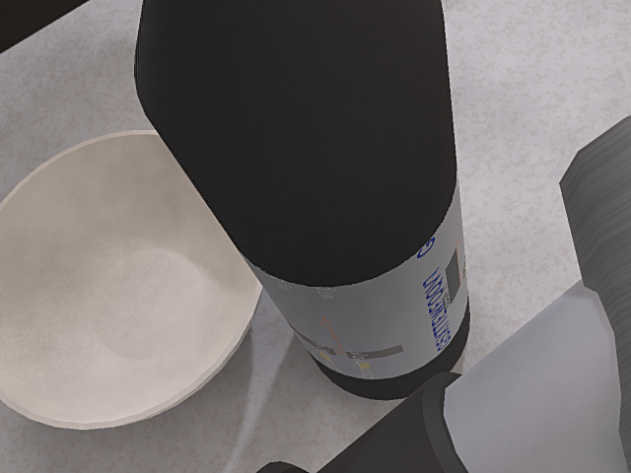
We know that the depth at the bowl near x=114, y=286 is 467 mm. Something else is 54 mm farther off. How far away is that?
It works out to 521 mm.
